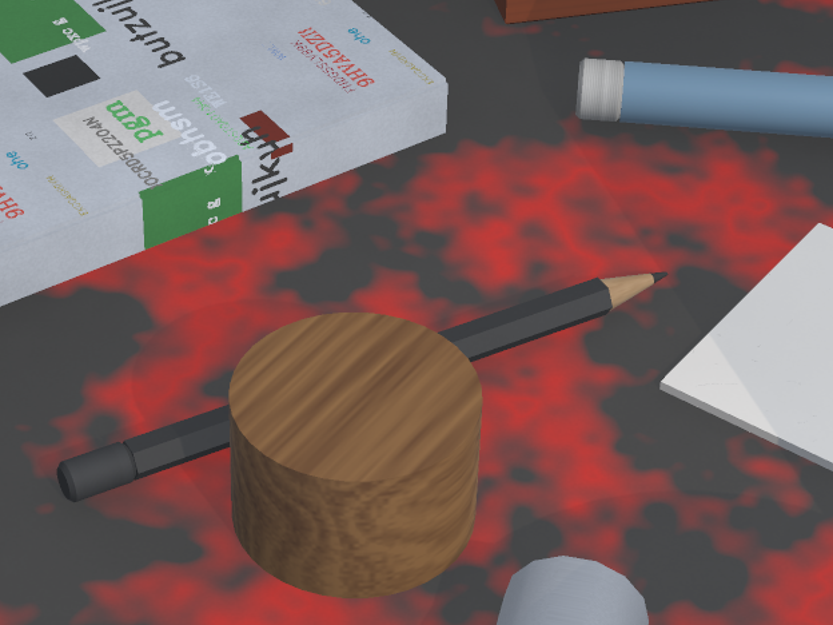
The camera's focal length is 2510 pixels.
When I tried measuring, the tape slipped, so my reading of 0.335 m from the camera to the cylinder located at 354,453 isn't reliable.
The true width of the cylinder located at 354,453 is 0.047 m.
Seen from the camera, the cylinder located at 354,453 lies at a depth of 0.468 m.
